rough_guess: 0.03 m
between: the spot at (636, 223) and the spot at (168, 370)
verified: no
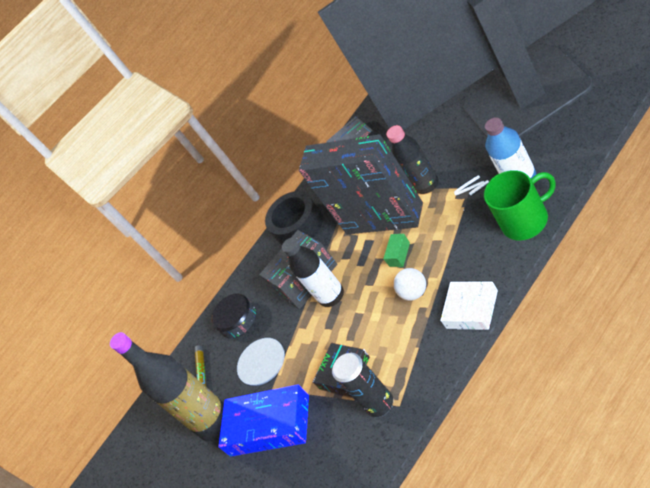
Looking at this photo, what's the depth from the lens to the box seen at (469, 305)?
~1.69 m
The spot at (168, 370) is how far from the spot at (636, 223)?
~1.51 m
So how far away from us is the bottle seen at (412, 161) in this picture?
~1.85 m
